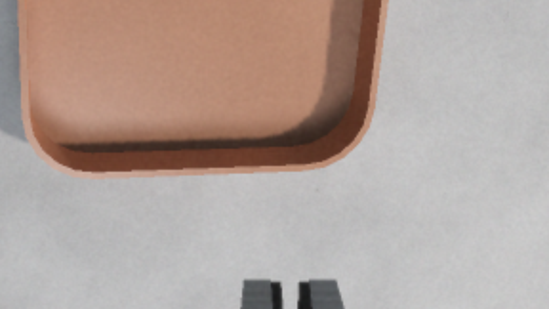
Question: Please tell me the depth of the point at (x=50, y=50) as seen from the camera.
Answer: 24 cm

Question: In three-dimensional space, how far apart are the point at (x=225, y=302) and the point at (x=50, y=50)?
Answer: 11 cm

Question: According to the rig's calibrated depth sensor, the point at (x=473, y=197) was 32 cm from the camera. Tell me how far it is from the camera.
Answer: 32 cm

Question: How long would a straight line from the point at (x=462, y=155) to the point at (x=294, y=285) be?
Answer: 7 cm

